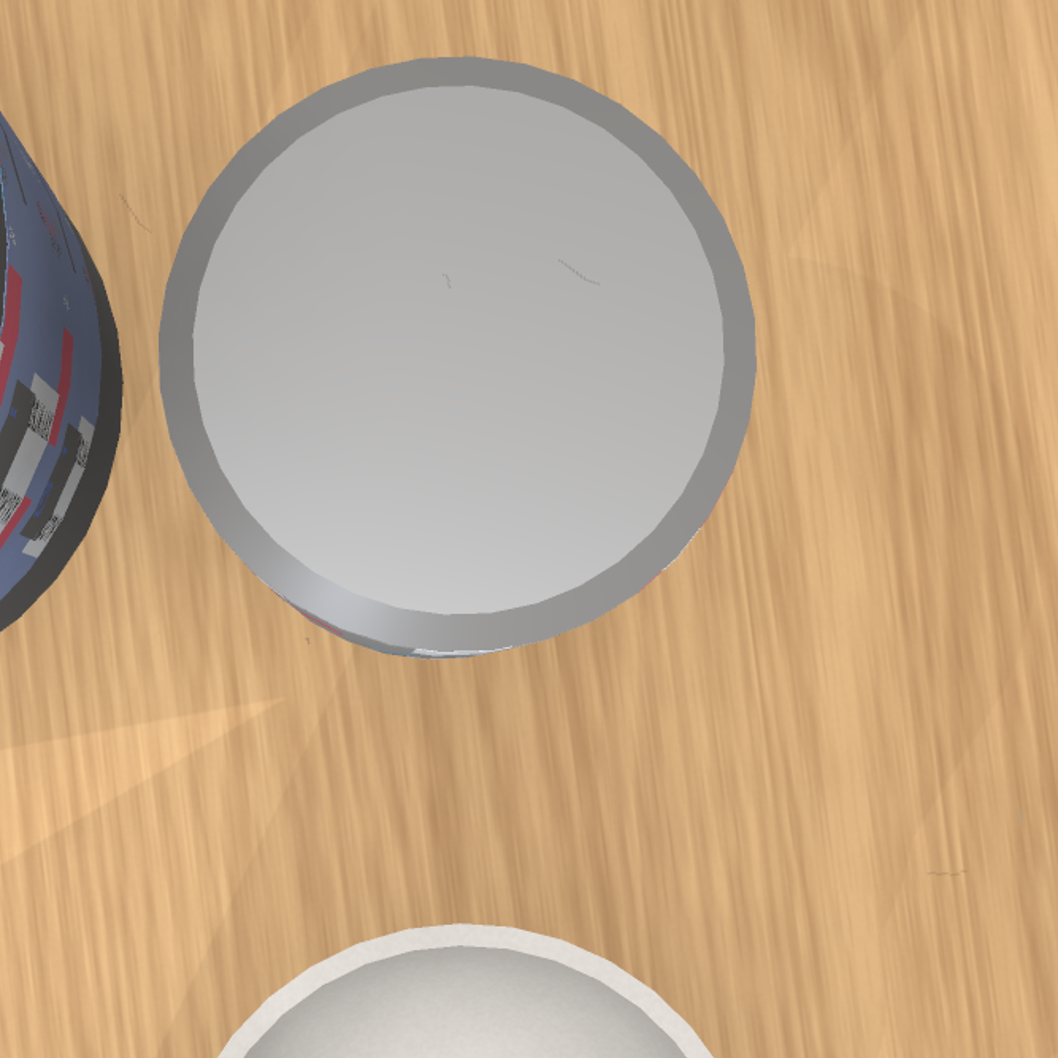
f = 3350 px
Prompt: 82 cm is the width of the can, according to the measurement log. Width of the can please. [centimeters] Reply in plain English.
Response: It looks closer to 6.5 cm, so I'd double-check that 82 cm.

